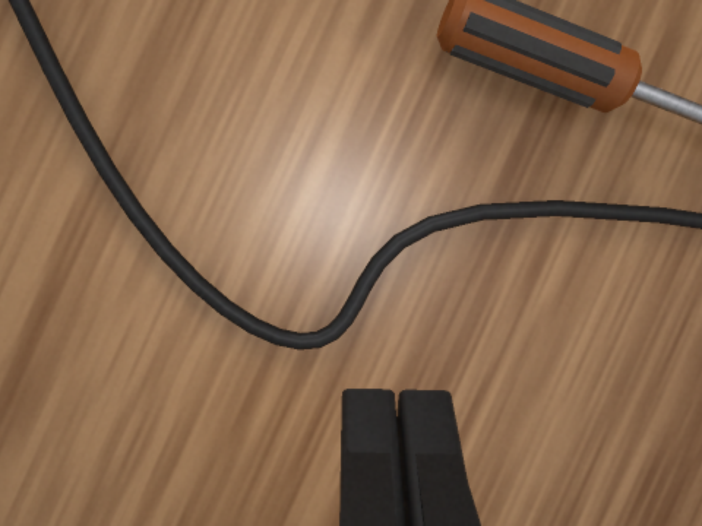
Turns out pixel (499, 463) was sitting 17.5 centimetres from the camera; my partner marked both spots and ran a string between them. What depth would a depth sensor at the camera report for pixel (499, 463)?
You said it's 17.5 centimetres.

